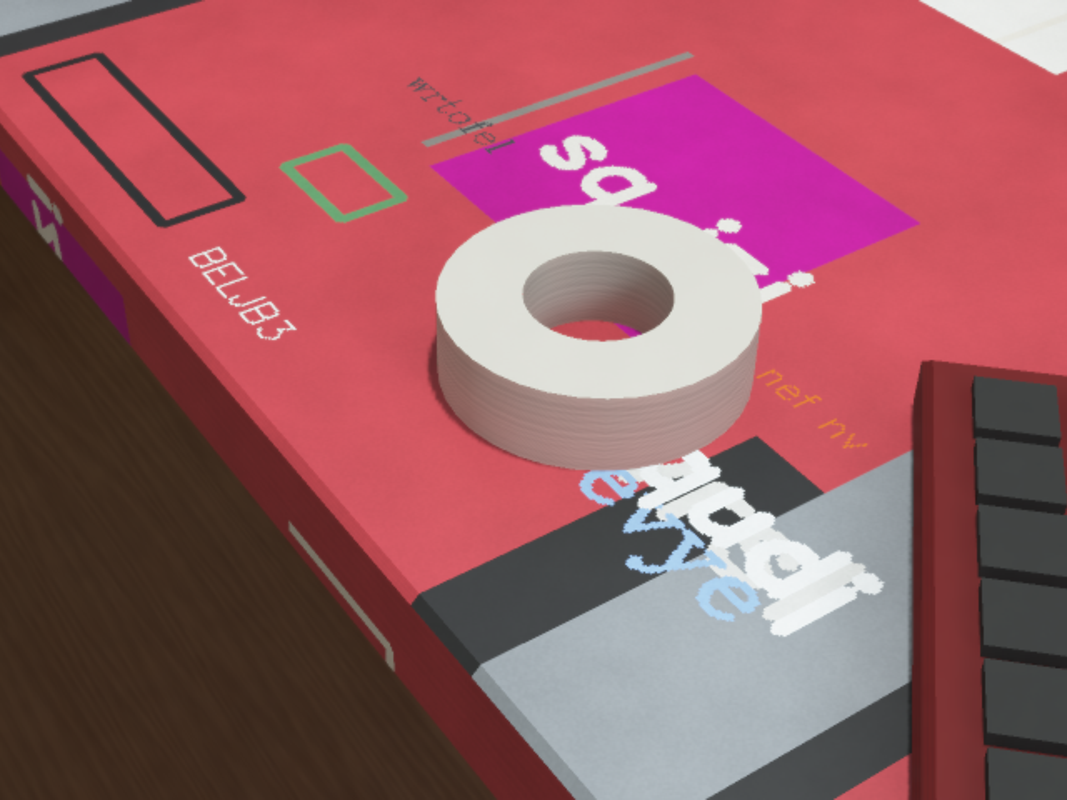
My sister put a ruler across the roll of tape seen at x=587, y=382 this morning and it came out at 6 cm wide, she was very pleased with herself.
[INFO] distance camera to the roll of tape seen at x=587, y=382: 31.1 cm
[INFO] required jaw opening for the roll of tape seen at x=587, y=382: 6 cm
